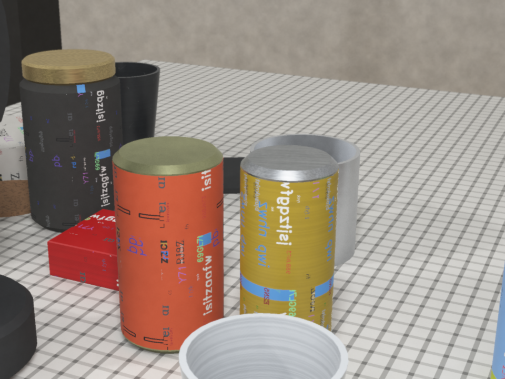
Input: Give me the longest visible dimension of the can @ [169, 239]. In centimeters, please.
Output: Probably 13.3 centimetres.
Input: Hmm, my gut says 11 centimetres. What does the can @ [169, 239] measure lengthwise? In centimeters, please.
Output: Probably 13.3 centimetres.
